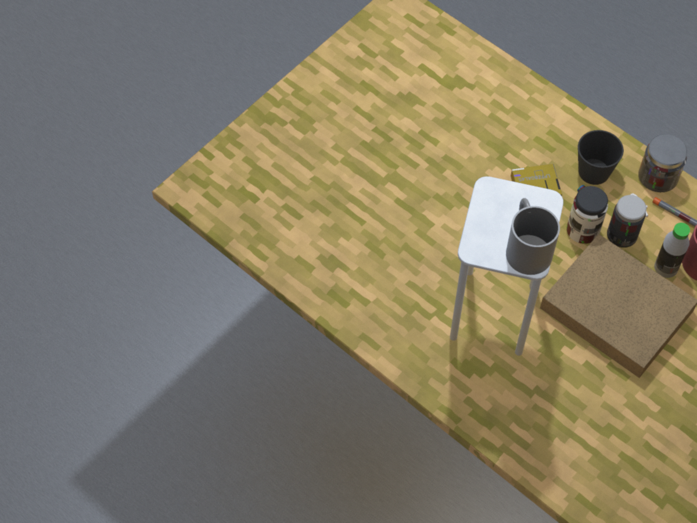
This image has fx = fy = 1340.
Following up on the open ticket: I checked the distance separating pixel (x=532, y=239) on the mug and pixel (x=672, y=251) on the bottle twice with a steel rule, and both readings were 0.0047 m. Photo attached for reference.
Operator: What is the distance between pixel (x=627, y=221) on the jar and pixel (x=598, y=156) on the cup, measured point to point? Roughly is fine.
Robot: 0.2 m
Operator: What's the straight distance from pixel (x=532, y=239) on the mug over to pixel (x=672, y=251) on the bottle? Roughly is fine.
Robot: That 0.0047 m doesn't fit this picture. I'd estimate 0.4 m.
